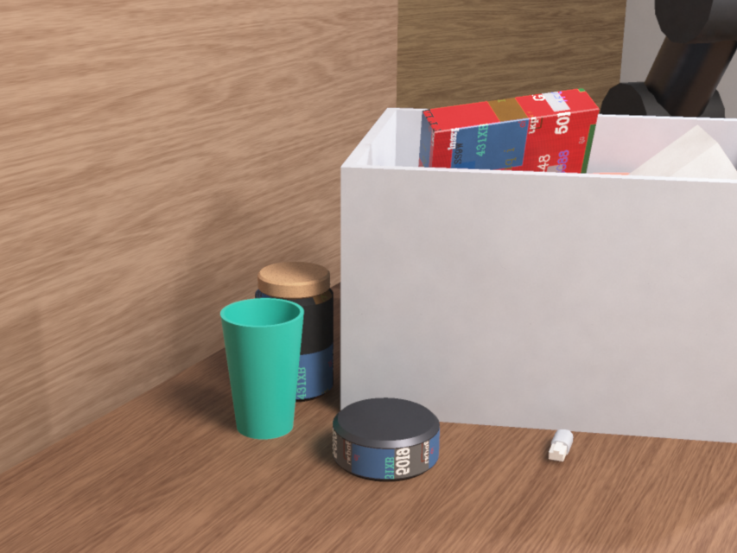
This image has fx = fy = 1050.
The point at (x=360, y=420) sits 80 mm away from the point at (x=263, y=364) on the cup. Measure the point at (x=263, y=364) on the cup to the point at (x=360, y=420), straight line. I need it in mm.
80 mm.
